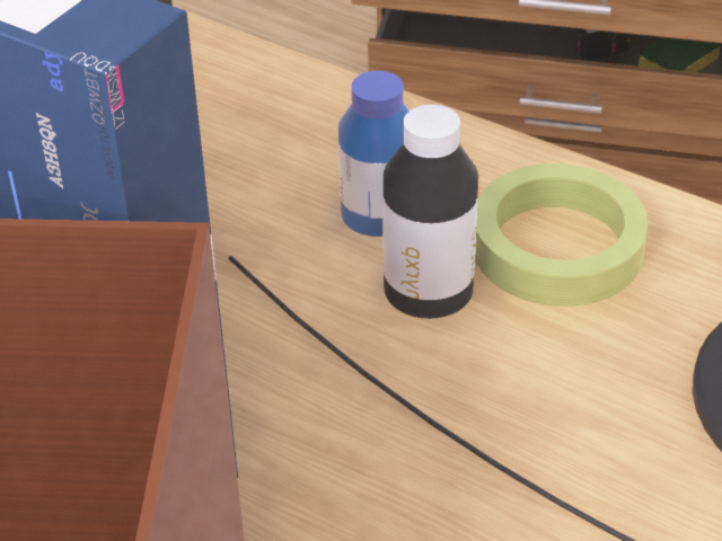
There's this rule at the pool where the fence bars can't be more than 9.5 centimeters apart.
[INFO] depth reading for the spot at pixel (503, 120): 229 centimeters
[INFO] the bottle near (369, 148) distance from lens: 87 centimeters
